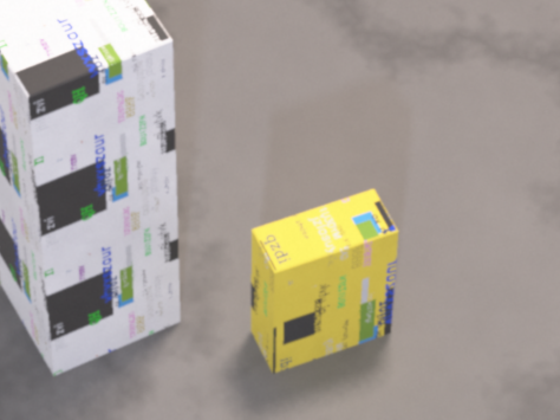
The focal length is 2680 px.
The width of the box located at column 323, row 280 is 0.08 meters.
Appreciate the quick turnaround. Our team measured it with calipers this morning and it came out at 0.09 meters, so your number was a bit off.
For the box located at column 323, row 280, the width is 0.09 meters.
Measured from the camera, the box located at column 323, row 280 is 1.54 meters away.
